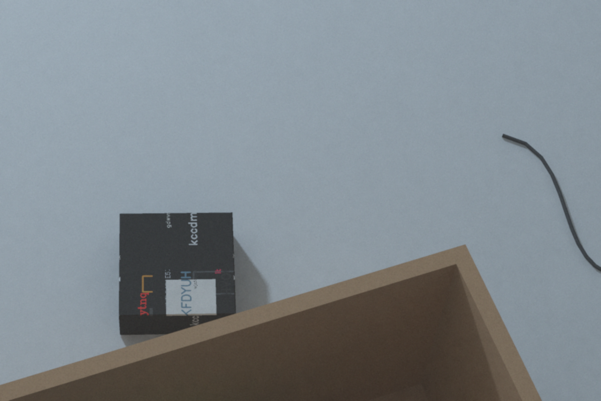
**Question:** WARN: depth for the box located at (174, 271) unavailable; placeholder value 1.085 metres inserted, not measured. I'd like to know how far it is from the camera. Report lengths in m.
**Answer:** 1.122

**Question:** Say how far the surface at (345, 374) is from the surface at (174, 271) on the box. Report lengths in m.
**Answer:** 0.148

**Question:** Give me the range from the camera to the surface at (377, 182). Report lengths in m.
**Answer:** 1.207

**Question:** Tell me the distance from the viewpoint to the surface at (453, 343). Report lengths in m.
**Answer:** 1.024

